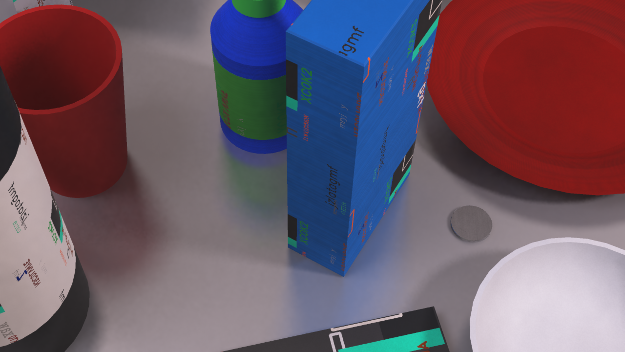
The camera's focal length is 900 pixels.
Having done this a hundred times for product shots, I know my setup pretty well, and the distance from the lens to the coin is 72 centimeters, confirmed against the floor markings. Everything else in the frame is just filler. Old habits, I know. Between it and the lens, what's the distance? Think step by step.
Distance from the camera ≈ 72.0 cm (from the question)
No estimate is needed, so the answer is 72.0 cm.
